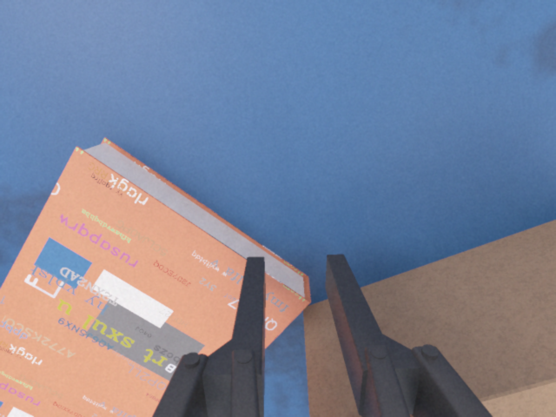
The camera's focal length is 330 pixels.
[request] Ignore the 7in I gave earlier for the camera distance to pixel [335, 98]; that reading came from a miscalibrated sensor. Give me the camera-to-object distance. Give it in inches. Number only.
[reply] 6.3
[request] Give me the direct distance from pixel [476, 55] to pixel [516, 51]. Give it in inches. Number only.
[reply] 0.7
